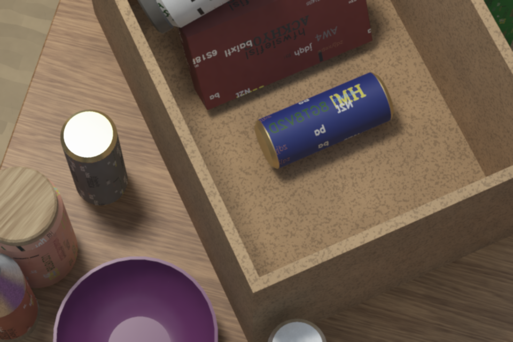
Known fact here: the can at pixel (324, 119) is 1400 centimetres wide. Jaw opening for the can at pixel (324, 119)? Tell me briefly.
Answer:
It looks closer to 5 centimetres, so I'd double-check that 1400 centimetres.
